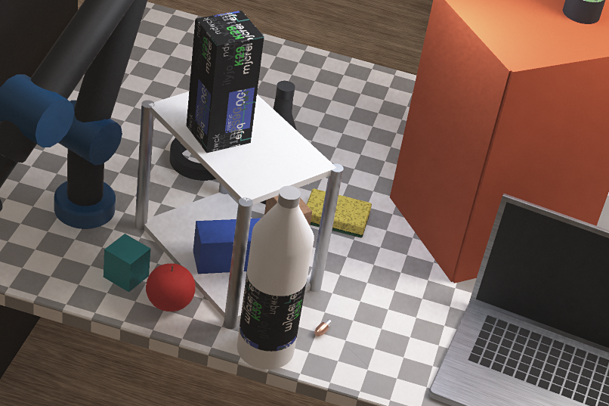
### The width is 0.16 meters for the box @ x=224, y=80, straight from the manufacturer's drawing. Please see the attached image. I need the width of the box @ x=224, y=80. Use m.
0.16

